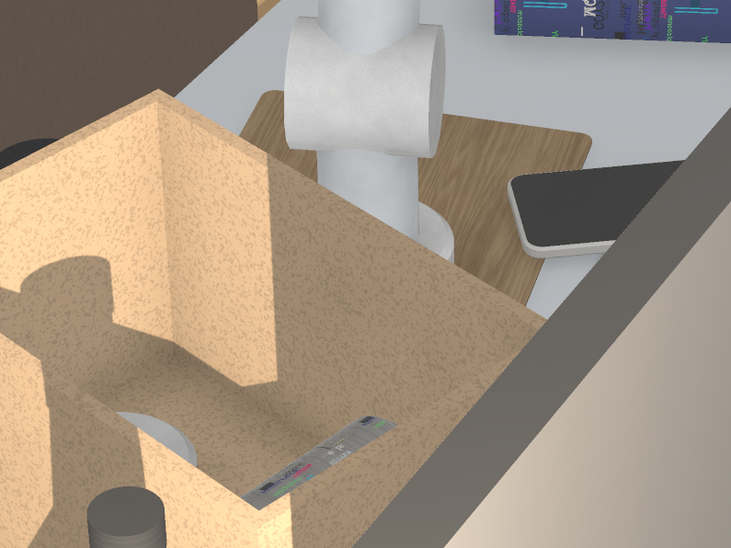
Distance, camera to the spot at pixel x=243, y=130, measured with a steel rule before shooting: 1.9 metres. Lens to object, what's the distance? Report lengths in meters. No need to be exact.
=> 1.9
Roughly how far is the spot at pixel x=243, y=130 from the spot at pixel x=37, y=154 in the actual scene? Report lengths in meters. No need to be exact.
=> 0.3
